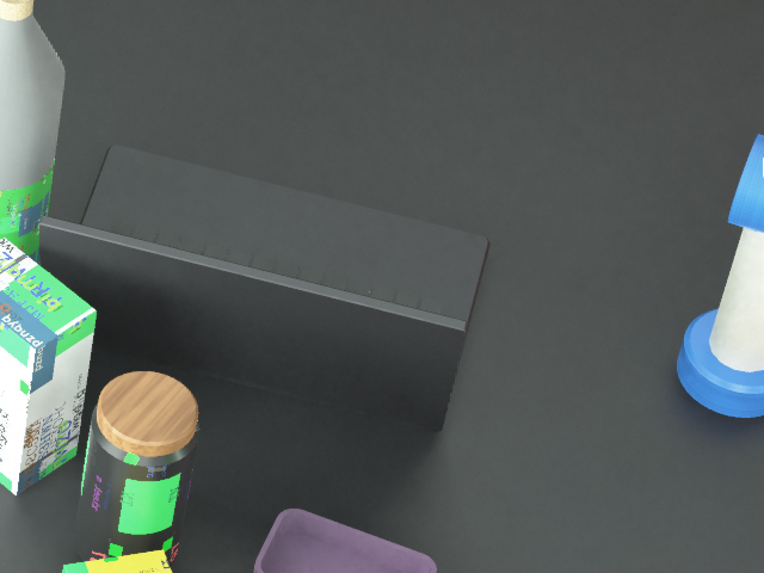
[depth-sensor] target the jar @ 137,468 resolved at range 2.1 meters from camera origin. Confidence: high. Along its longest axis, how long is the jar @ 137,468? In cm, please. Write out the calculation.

Depth = 210.0 cm, as given
Opposite edges: (126, 554), (153, 372)
Span in pixels = √((153 - 126)² + (554 - 372)²) = 184 px
Focal length ≈ 3960 px
True span = depth · span in pixels / focal length = 210.0 · 184 / 3960 = 9.8 cm
